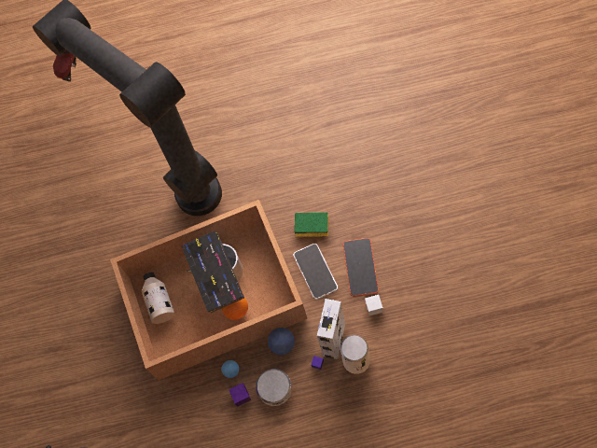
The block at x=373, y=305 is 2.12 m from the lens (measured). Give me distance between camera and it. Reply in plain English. The range from the camera to the block at x=373, y=305 is 2.12 m.
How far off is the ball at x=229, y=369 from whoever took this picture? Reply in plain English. Along the camera's viewing axis, the ball at x=229, y=369 is 2.09 m out.
